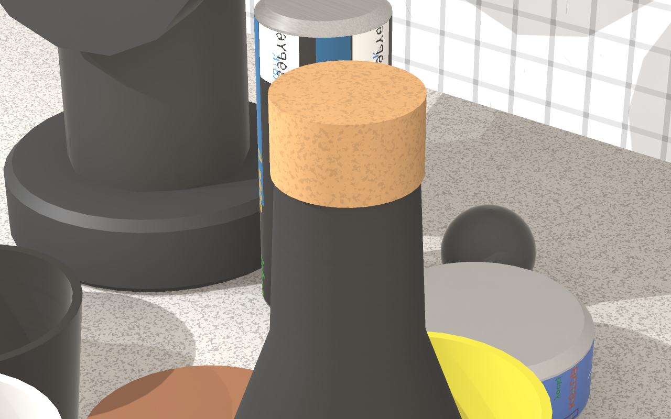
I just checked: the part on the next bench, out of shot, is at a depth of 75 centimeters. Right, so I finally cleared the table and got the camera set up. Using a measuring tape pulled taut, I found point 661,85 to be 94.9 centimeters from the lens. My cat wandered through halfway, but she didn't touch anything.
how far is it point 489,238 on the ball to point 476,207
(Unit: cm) 2
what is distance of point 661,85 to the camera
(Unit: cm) 94.9
